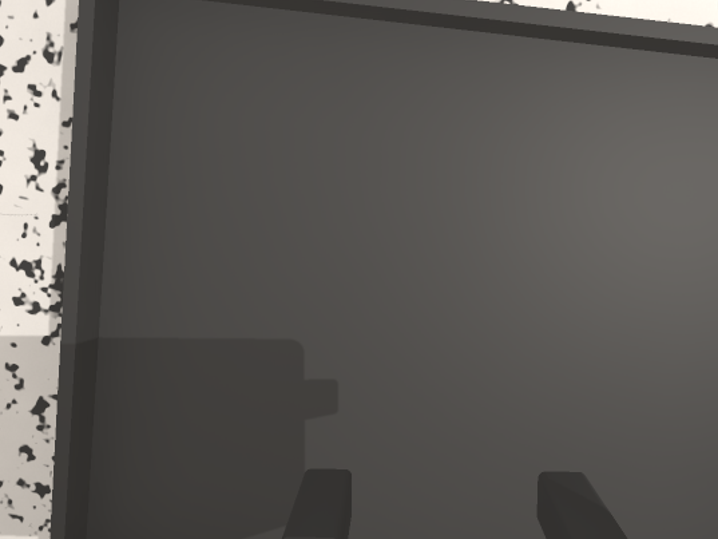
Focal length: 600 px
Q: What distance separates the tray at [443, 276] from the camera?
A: That's 23.3 cm.
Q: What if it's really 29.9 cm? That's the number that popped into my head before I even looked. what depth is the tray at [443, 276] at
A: The camera is 23.3 cm from the tray at [443, 276].
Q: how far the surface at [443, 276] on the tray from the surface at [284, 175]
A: Roughly 7.3 cm.
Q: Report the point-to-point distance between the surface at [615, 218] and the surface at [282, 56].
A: Estimated: 14 cm.
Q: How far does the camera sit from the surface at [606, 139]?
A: Approximately 22.2 cm.
